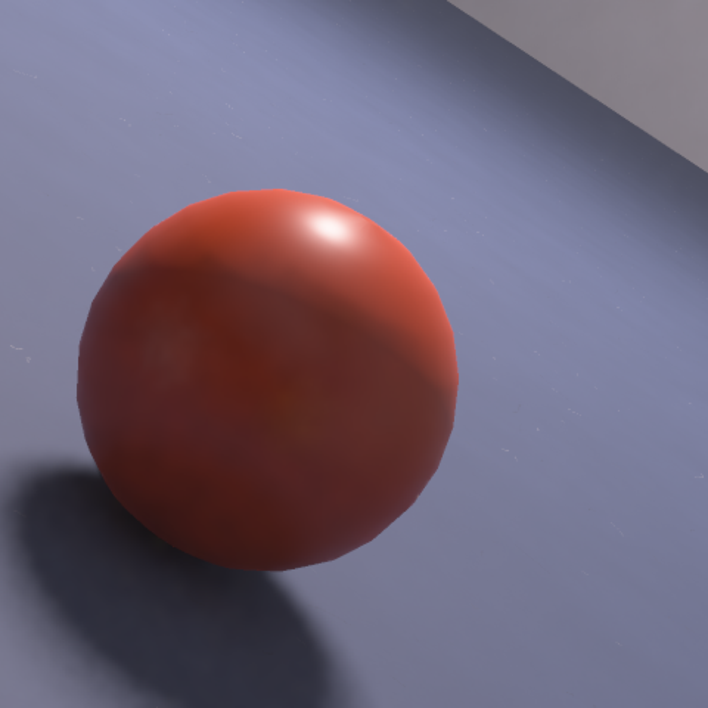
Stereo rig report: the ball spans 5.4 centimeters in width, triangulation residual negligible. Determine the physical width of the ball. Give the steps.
True size = 5.4 cm (from the question)
No estimate is needed, so the answer is 5.4 cm.
